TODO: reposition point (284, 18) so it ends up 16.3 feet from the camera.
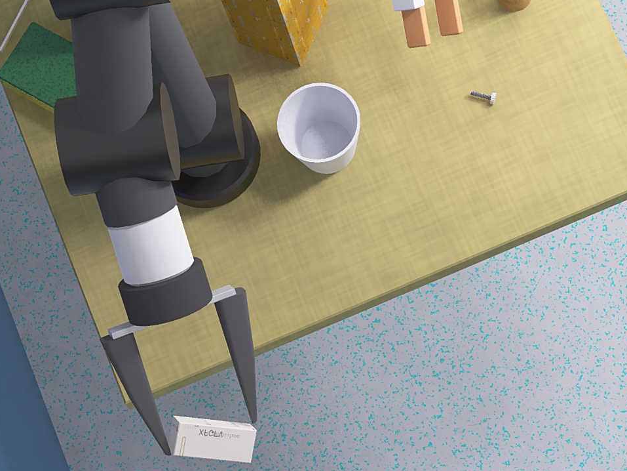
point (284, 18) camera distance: 7.8 feet.
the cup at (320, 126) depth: 8.2 feet.
